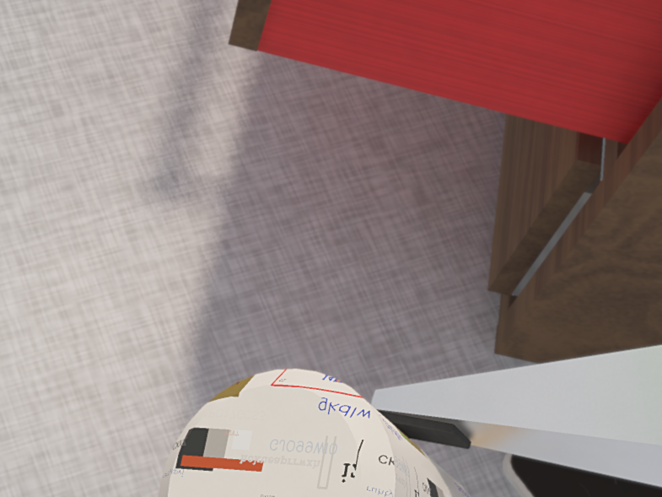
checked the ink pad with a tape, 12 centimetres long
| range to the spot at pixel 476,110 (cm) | 81.4 |
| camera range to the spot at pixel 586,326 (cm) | 70.6 |
